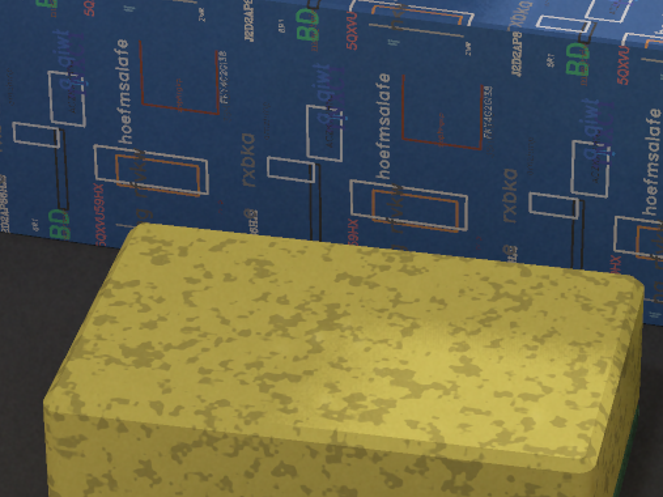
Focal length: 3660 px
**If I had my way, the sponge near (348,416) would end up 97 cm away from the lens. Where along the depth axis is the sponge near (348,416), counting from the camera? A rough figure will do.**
The sponge near (348,416) is at a depth of 72 cm.

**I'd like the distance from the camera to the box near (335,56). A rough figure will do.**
Seen from the camera, the box near (335,56) lies at a depth of 80 cm.

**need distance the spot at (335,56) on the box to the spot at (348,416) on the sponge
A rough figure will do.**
The segment joining the spot at (335,56) on the box and the spot at (348,416) on the sponge has a length of 11 cm.

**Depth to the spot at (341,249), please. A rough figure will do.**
The range from the camera to the spot at (341,249) is 77 cm.

